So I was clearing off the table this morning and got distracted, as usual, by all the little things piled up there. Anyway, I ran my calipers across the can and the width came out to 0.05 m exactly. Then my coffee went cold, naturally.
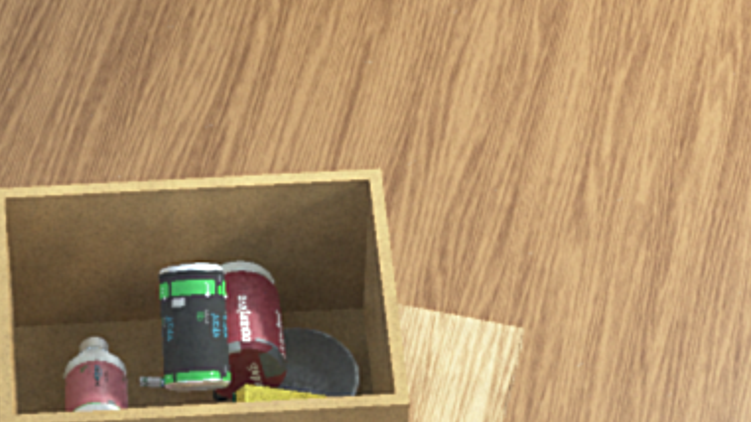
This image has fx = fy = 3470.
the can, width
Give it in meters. 0.05 m
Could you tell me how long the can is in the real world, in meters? 0.1 m
